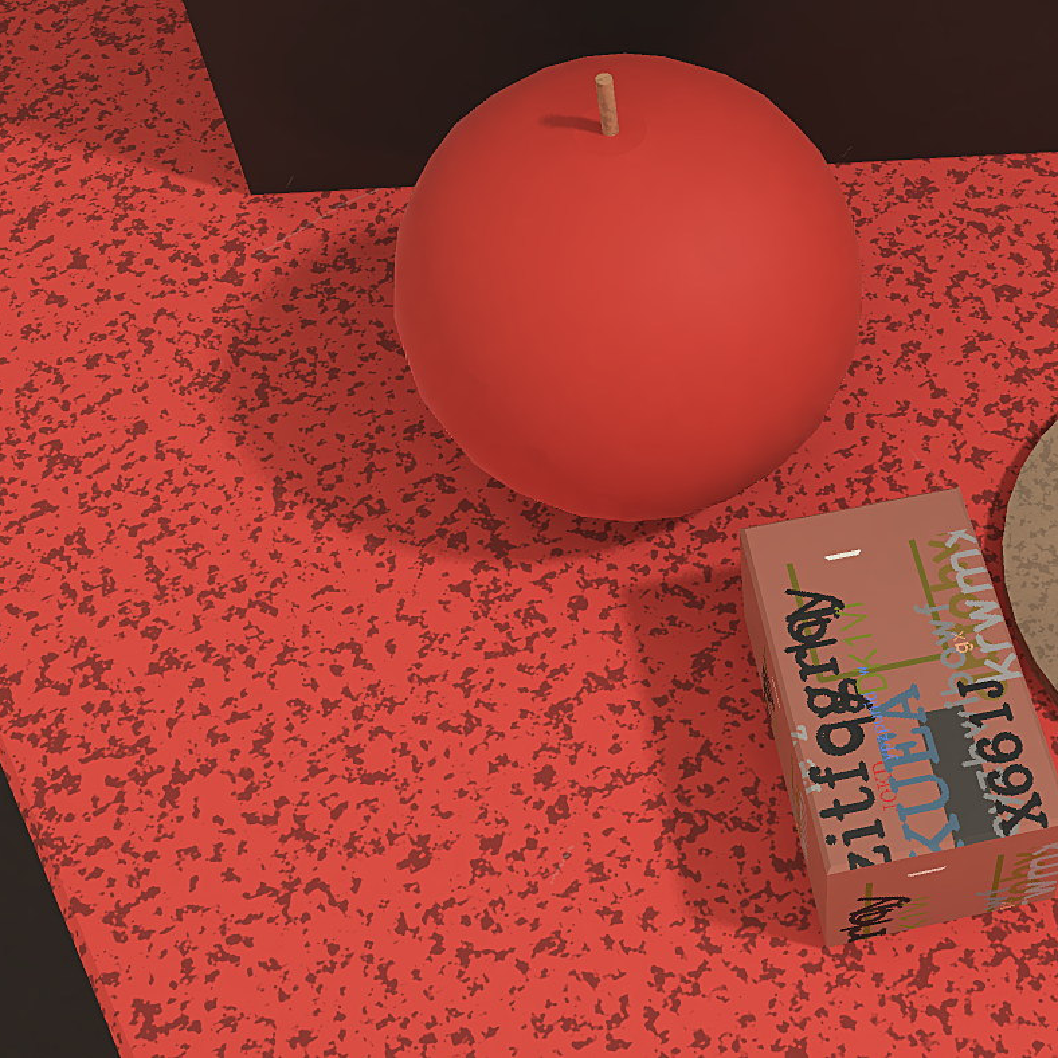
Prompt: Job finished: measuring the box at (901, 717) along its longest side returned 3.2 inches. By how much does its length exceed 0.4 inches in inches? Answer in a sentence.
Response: That would be 2.8 inches.

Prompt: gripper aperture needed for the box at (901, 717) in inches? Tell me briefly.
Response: 1.9 inches wide.

